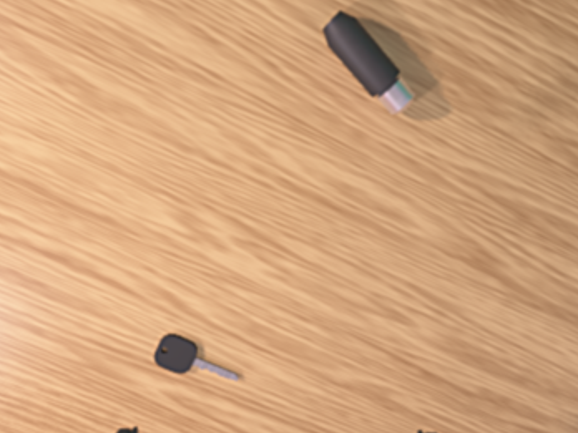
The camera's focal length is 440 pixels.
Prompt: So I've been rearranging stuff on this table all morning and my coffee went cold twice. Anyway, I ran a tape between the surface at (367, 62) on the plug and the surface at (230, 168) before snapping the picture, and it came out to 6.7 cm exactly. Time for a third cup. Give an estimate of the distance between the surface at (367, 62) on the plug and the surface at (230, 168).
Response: It's 6.7 cm.

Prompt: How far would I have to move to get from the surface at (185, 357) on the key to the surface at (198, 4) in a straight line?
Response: It comes to 15.2 cm.

